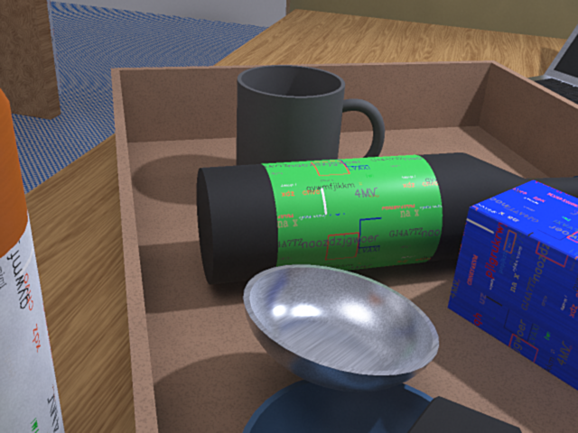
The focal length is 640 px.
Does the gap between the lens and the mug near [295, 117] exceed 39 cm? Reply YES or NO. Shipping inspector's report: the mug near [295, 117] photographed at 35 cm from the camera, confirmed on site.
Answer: NO
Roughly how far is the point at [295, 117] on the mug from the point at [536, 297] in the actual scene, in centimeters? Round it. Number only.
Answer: 16
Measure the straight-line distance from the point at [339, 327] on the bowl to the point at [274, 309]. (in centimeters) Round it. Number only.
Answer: 3
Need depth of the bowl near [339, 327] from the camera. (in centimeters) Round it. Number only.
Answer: 25
